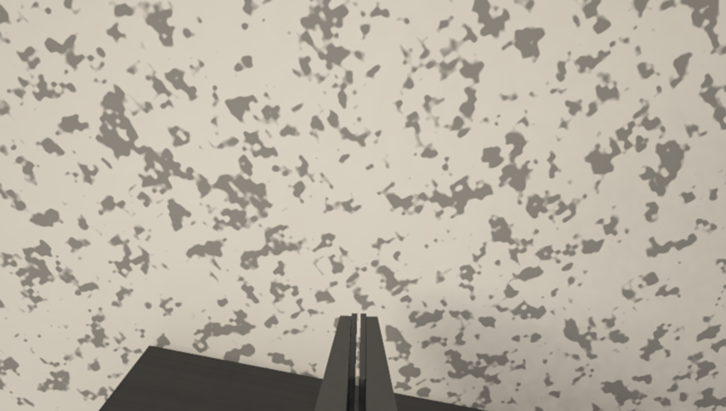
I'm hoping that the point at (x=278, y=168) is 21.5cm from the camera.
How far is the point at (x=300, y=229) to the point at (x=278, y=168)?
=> 2cm
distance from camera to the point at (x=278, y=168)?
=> 12.5cm
